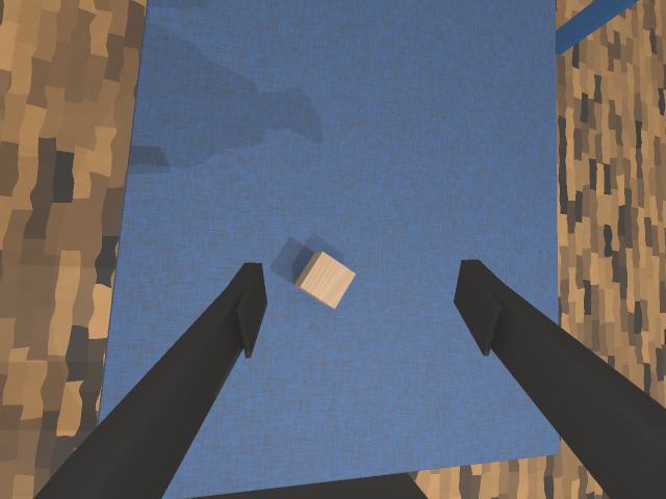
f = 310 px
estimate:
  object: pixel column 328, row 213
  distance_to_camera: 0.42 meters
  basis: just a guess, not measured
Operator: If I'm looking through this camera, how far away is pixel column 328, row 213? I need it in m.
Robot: Approximately 0.381 m.
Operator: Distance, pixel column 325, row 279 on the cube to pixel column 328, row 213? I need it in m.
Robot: Approximately 0.091 m.
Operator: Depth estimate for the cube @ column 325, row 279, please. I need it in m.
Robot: Approximately 0.329 m.
